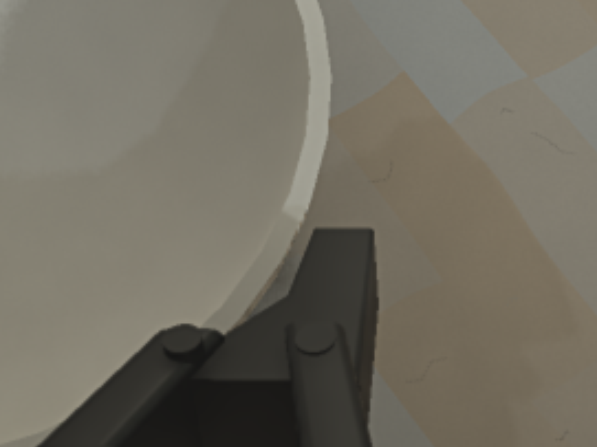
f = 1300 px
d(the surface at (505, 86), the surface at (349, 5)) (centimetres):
3
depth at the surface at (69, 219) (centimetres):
21
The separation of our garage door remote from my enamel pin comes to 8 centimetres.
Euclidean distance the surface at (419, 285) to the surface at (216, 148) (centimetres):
4
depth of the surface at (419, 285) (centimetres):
21
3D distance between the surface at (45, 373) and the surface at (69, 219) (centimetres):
3
